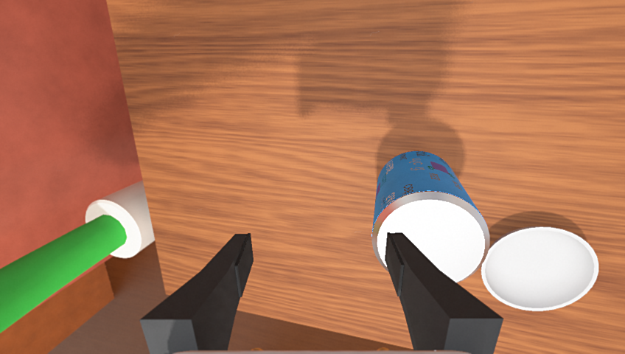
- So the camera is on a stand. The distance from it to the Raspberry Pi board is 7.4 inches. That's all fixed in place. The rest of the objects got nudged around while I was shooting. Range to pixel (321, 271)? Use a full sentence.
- The distance from the camera to pixel (321, 271) is 13.9 inches.
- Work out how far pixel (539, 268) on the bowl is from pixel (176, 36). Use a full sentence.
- In the real scene, pixel (539, 268) on the bowl and pixel (176, 36) are separated by 17.2 inches, point to point.
